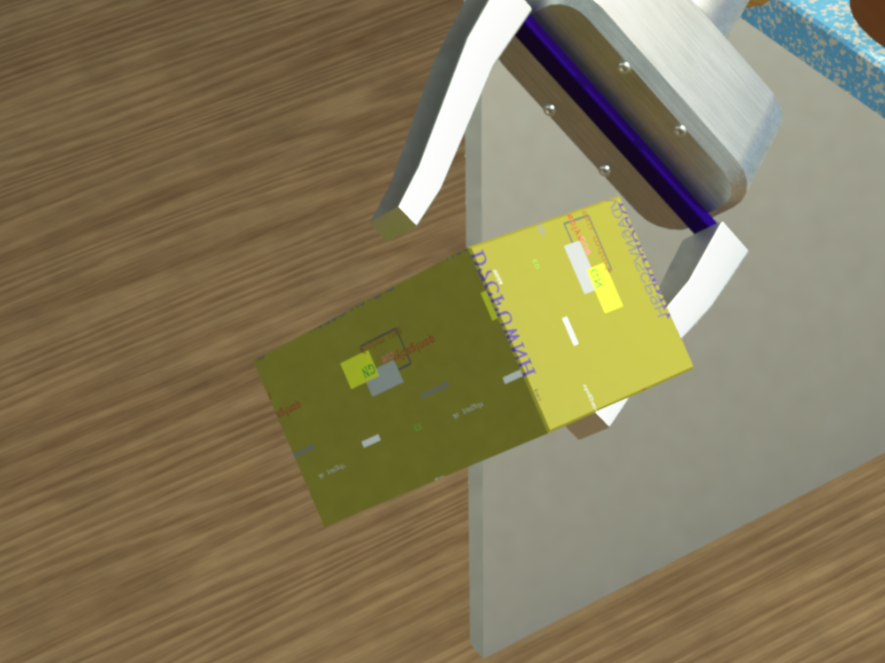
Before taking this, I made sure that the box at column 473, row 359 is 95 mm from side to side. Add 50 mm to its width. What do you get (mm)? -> 145 mm
